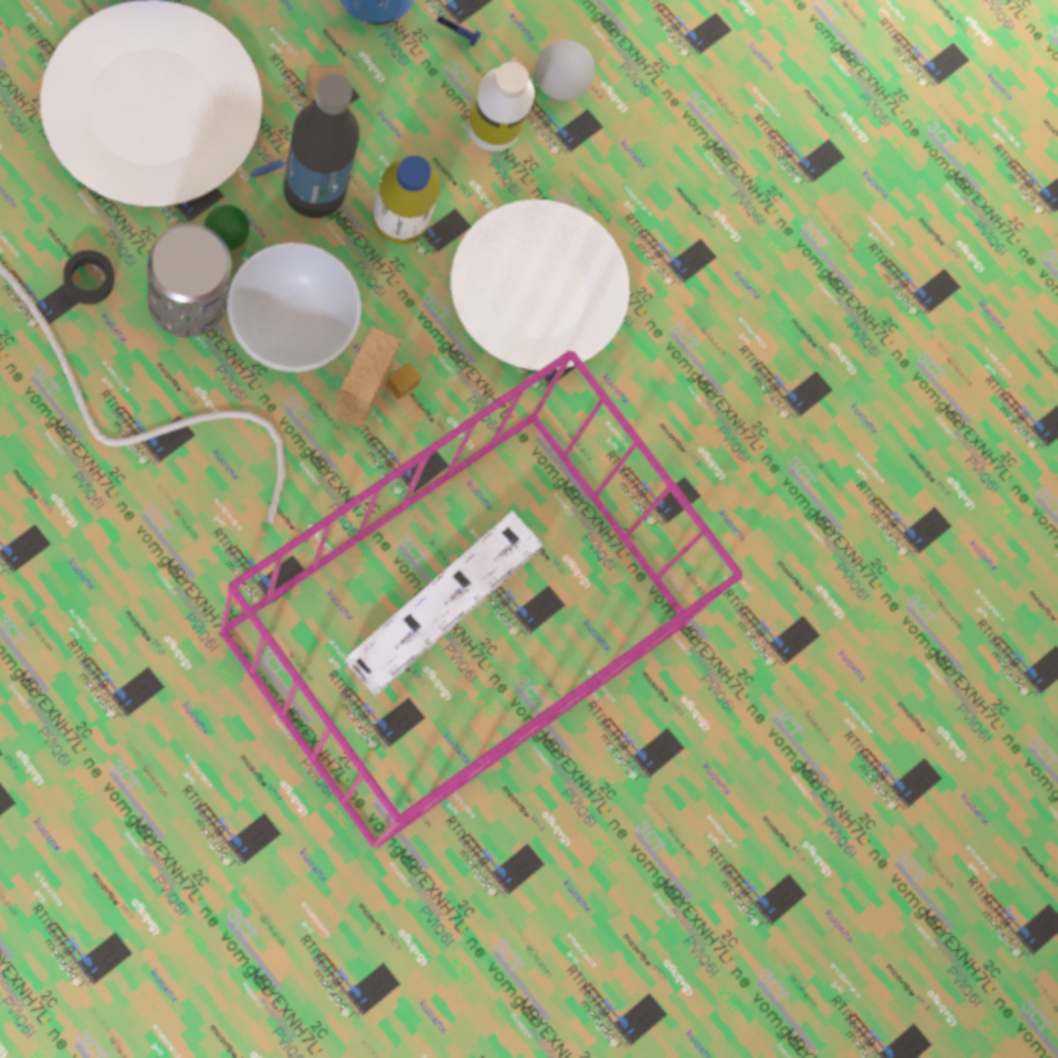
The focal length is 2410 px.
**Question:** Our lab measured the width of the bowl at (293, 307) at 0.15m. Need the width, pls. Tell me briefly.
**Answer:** 0.15m wide.

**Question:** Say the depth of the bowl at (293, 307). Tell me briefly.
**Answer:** It's 2.79m away.

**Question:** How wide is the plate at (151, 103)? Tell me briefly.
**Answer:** 0.26m

